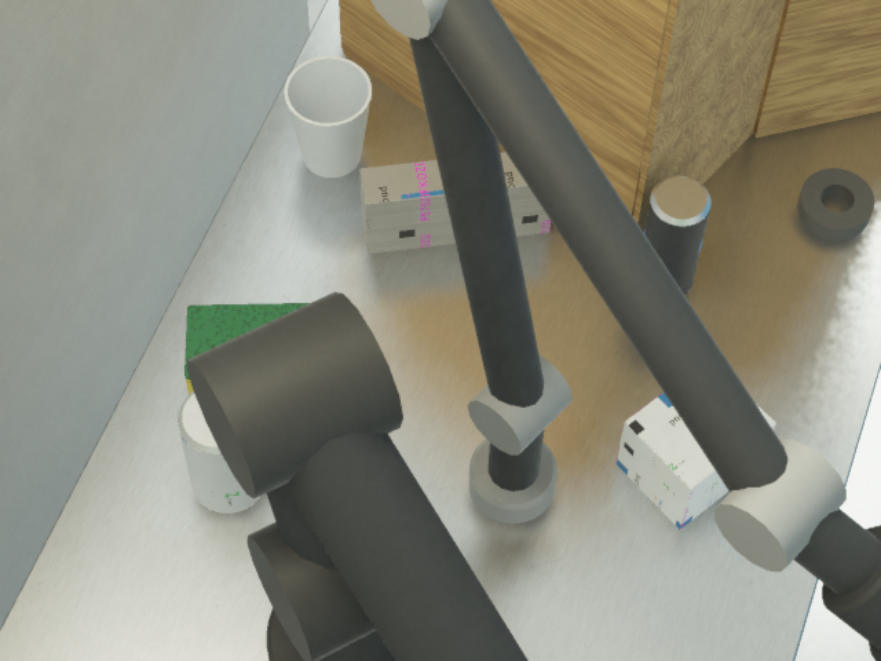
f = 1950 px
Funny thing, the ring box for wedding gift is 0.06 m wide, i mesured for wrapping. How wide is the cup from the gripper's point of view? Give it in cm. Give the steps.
Distance ≈ 179.4 cm
Edge pixels: (291, 117), (366, 117)
Apparent span = 366 − 291 = 75 px
Physical span = distance × apparent span / focal length = 179.4 × 75 / 1950 = 6.9 cm
